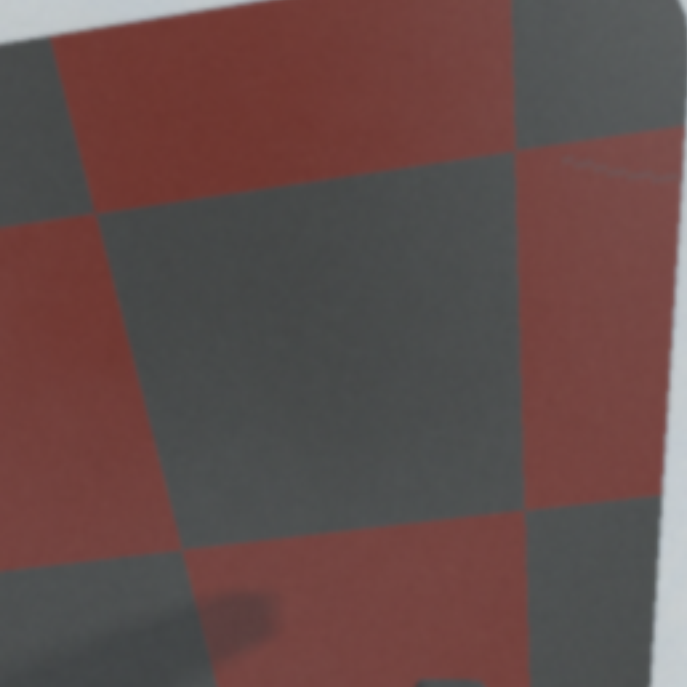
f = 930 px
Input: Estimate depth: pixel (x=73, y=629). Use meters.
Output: About 0.123 m.
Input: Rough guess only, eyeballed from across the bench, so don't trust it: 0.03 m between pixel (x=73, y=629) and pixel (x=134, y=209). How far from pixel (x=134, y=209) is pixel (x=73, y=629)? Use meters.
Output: About 0.06 m.
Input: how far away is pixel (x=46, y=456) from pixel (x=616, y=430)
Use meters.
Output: About 0.069 m.
